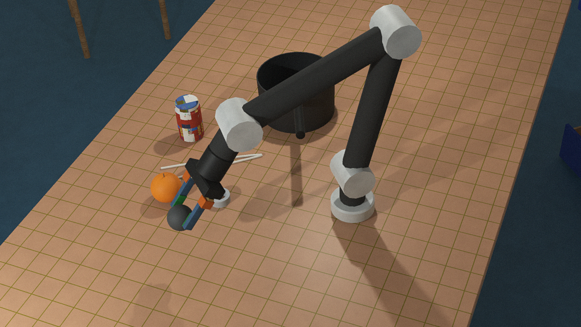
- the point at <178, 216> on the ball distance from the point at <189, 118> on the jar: 1.3 ft
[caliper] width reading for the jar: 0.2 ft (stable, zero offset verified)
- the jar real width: 0.2 ft
